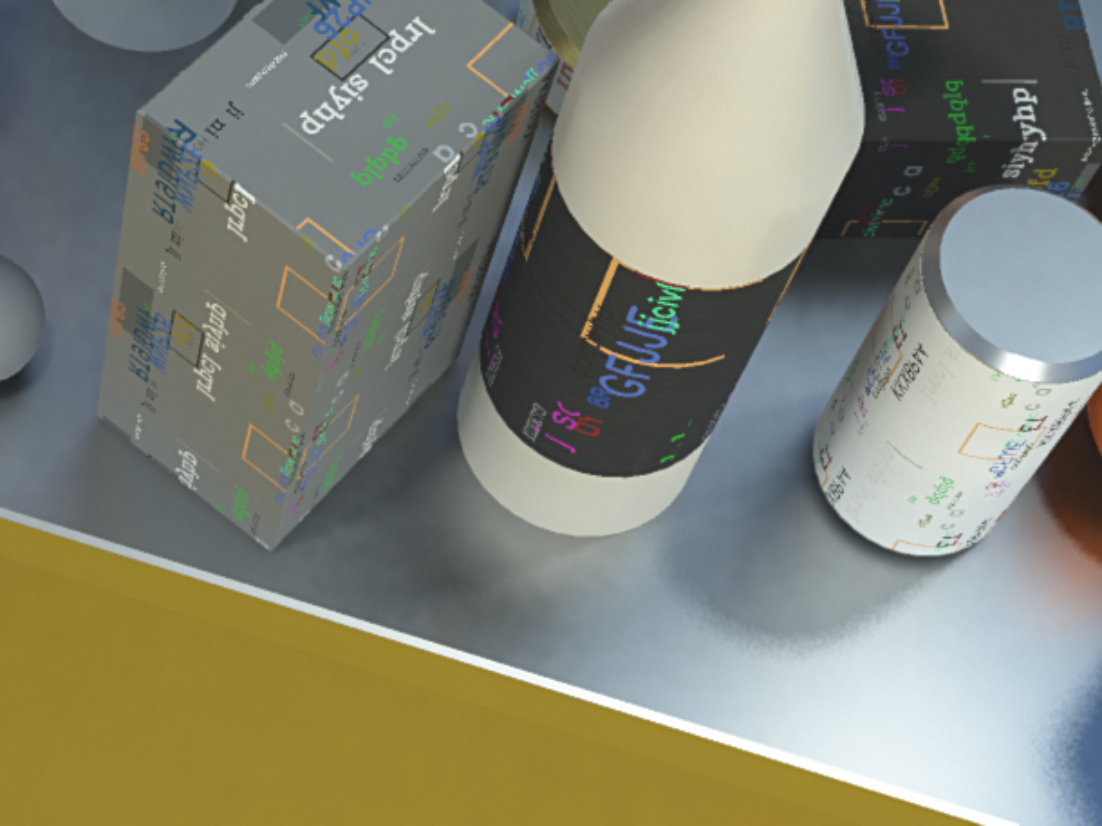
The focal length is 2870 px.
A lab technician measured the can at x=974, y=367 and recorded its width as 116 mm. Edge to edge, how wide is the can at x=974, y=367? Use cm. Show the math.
Actual span = 11.6 cm (as stated)
So the width is 11.6 cm.
